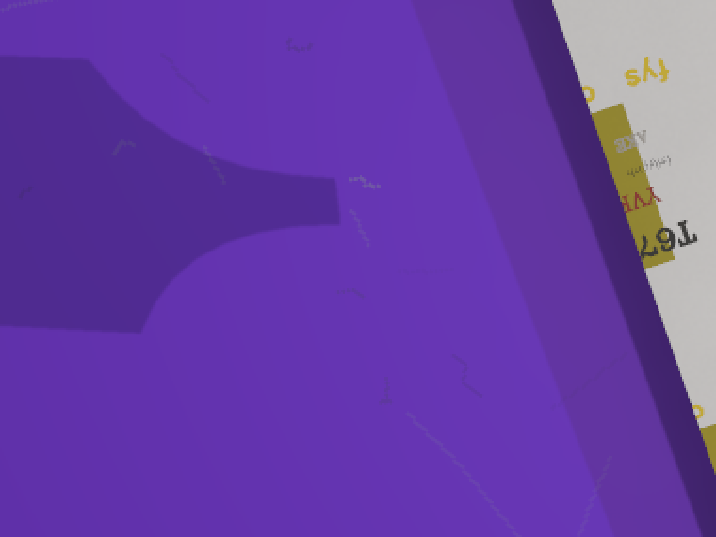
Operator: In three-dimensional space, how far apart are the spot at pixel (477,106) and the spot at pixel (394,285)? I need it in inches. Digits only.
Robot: 1.4
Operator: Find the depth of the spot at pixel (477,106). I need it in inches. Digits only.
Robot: 6.9
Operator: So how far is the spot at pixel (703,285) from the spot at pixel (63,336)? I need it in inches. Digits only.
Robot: 4.6
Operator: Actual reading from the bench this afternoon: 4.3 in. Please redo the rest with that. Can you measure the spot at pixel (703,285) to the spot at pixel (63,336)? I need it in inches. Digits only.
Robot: 4.3
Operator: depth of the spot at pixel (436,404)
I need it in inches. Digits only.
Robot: 7.1
